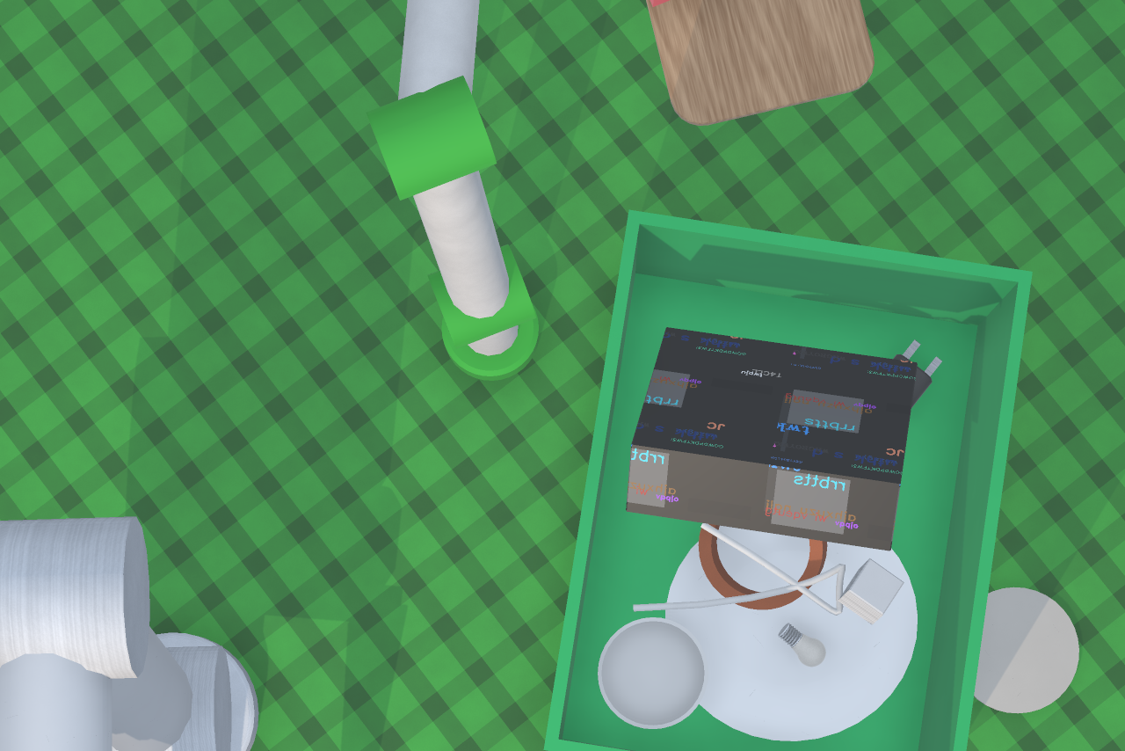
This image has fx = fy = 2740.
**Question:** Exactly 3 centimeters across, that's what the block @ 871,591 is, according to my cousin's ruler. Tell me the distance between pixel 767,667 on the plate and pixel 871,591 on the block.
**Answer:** approximately 14 centimeters

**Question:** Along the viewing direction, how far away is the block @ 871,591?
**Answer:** approximately 184 centimeters

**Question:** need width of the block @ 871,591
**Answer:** 3 centimeters

